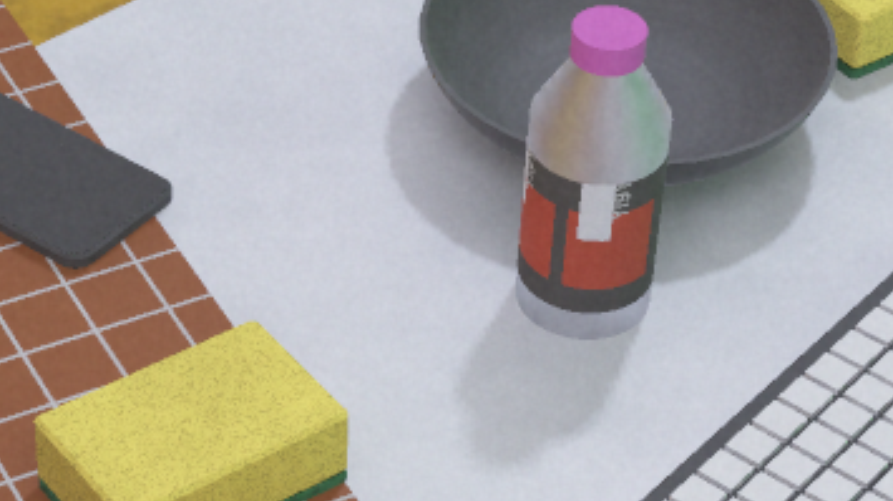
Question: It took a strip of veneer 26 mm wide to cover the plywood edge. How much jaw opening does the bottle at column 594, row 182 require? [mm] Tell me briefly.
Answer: roughly 55 mm

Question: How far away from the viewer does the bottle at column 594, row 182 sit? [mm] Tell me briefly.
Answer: Roughly 1161 mm.

